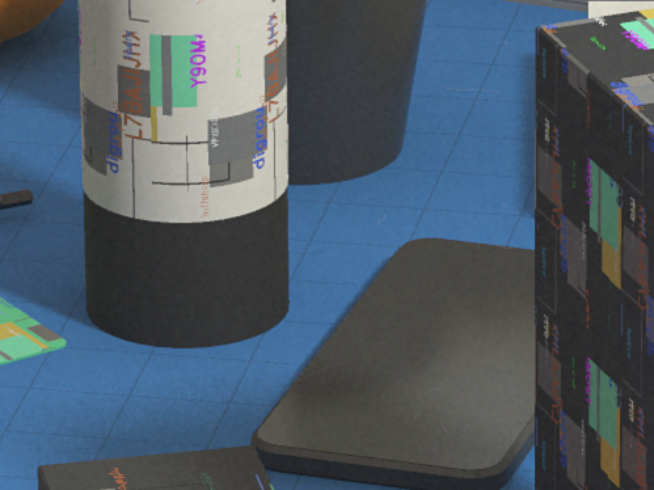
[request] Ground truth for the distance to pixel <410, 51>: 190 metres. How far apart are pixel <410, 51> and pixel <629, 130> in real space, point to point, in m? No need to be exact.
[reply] 0.4 metres
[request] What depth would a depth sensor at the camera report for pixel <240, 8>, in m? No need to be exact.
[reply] 2.1 metres
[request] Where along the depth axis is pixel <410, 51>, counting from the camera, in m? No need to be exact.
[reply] I think there's been a mix-up: it looks like 2.3 metres, not 190 metres.
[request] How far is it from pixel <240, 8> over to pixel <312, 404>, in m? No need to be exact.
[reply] 0.1 metres
